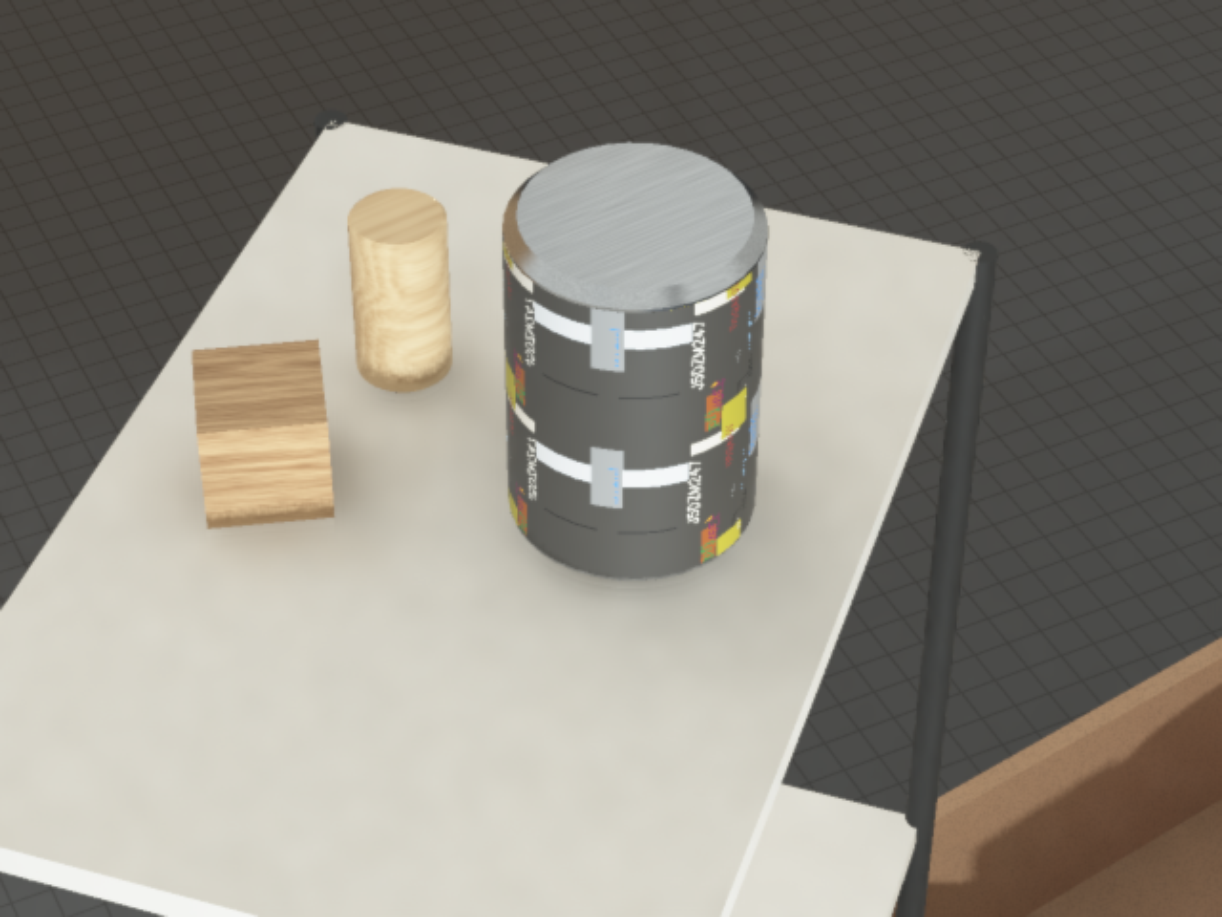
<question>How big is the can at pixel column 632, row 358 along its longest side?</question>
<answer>about 12.6 centimetres</answer>
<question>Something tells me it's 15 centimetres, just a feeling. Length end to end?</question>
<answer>about 12.6 centimetres</answer>
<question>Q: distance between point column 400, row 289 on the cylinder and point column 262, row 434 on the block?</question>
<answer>about 7 centimetres</answer>
